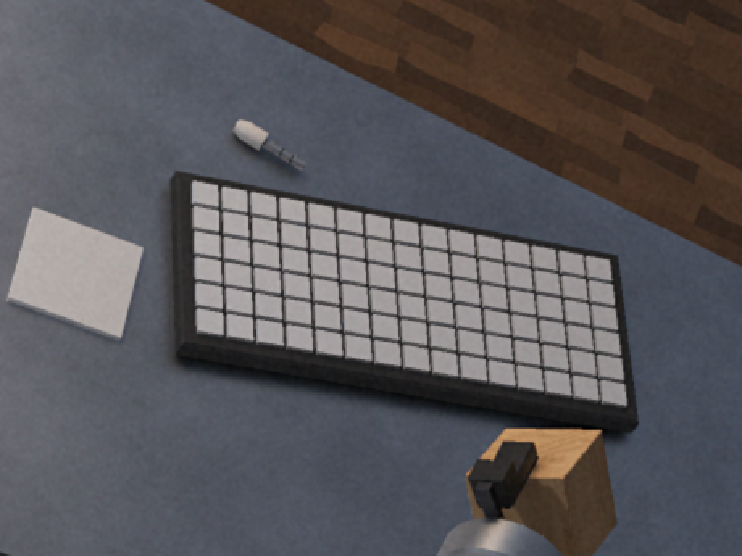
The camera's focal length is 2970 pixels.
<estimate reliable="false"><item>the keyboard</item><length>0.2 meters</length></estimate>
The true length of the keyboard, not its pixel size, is 0.3 meters.
